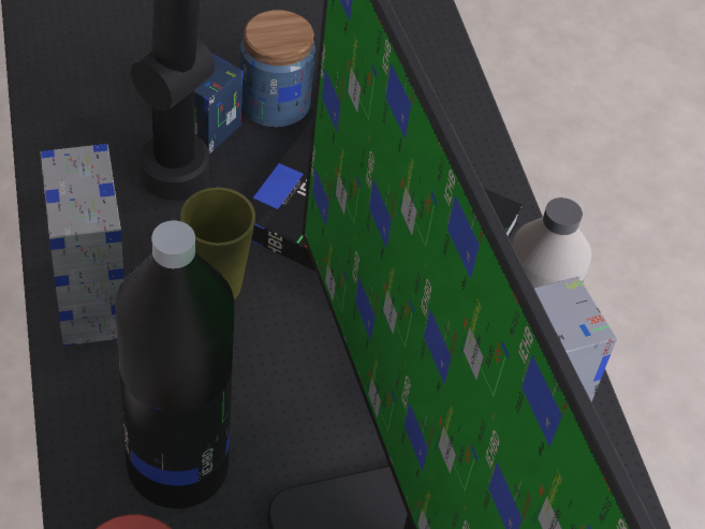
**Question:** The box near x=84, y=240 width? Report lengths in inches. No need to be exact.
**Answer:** 2in wide.

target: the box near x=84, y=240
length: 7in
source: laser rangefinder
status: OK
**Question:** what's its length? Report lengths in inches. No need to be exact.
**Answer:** It's 7in, as stated.

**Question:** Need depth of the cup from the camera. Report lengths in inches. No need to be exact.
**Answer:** 48in.

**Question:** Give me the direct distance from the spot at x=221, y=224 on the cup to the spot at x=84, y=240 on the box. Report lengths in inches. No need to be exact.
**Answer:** It comes to 7in.

